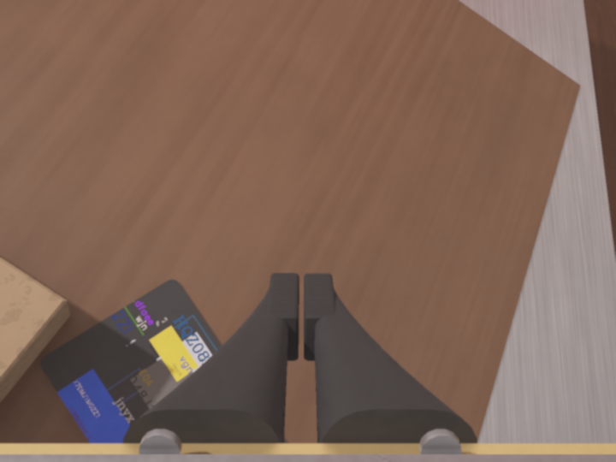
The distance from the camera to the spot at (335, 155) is 25 centimeters.
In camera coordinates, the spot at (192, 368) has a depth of 21 centimeters.
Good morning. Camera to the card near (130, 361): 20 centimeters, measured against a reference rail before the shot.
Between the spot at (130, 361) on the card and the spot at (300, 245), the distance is 8 centimeters.
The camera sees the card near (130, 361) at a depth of 20 centimeters.
